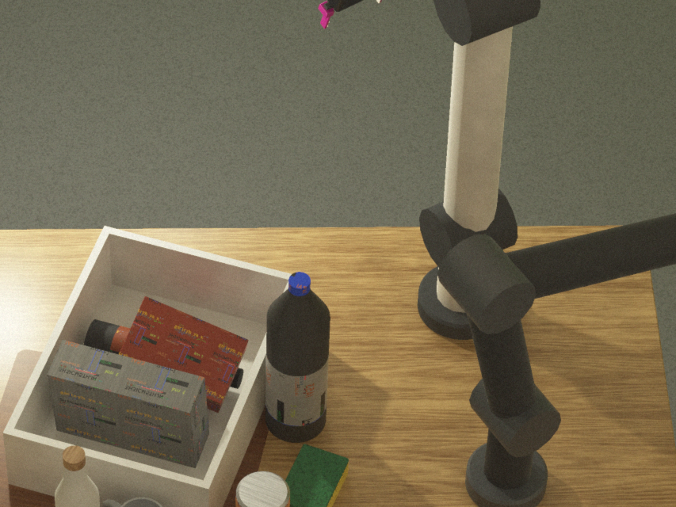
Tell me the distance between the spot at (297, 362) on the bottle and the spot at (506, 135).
1.49 m
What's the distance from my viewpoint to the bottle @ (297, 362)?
3.81 m
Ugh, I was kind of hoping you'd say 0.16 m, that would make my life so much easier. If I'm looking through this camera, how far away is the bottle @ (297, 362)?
3.81 m
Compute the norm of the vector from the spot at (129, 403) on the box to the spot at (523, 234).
0.74 m
